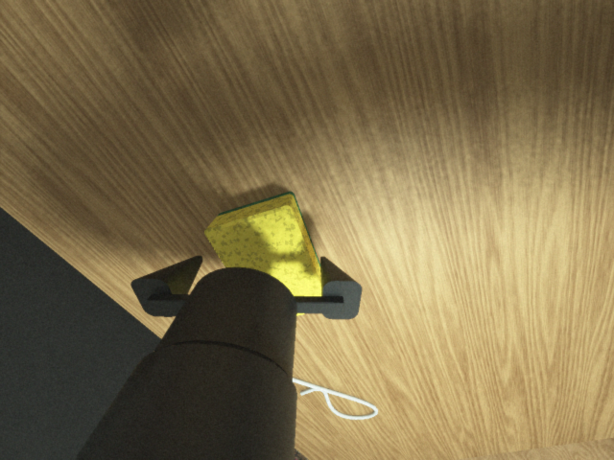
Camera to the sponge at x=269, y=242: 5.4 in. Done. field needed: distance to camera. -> 5.4 in
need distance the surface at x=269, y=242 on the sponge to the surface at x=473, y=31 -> 5.8 in
